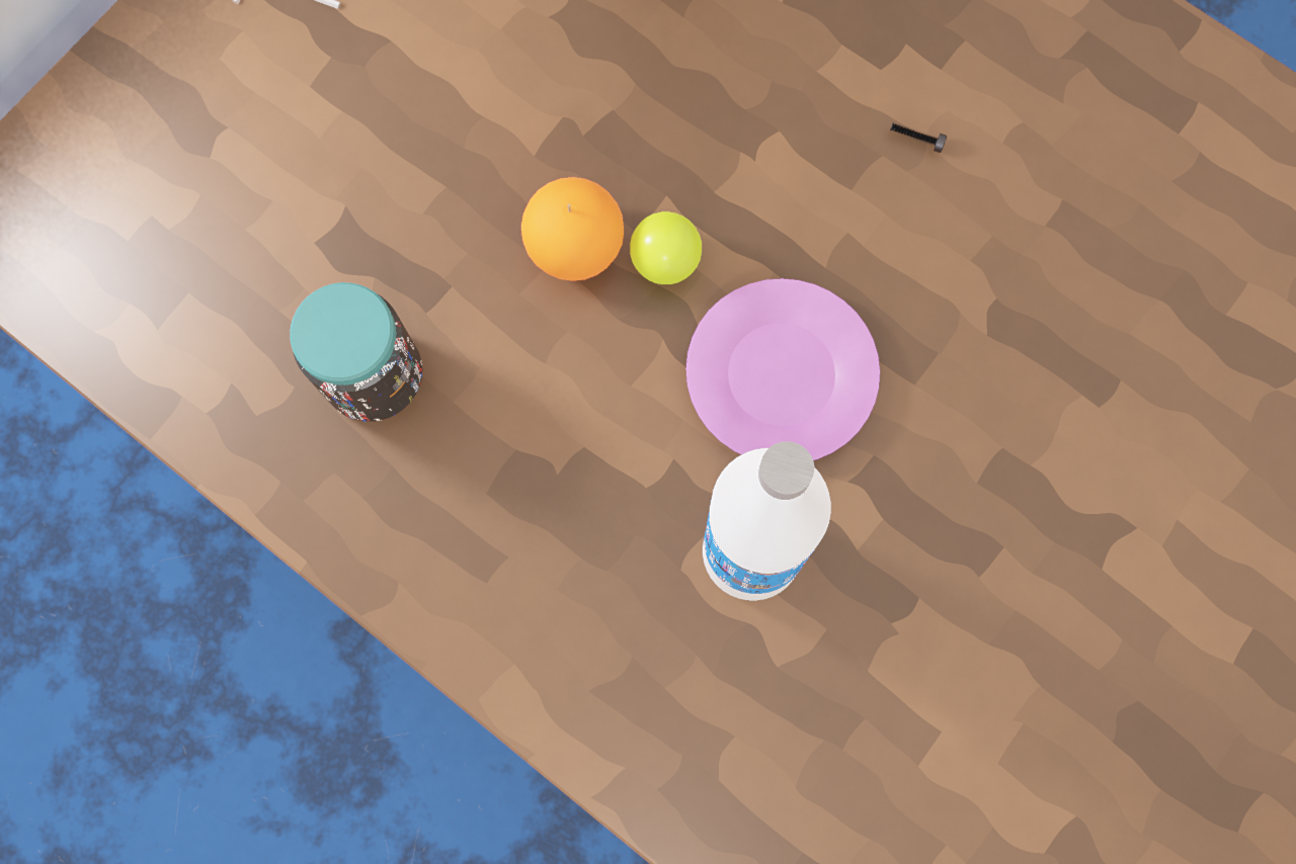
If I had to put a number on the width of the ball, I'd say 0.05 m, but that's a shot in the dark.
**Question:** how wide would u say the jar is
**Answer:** 0.08 m

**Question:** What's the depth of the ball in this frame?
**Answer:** 1.052 m

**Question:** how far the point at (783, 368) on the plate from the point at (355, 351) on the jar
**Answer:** 0.333 m

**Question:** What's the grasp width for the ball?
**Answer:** 0.055 m

